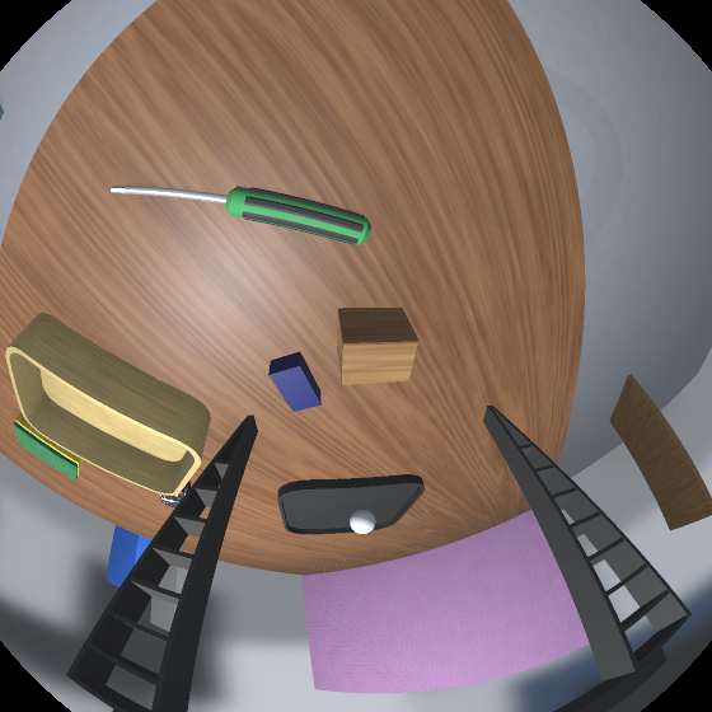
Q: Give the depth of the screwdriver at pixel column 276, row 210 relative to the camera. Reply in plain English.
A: Close to 4.5 inches.
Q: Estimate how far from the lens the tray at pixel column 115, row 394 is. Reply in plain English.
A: I'd estimate 5.9 inches.
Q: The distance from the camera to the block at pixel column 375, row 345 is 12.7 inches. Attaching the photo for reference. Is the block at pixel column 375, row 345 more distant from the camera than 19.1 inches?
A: no
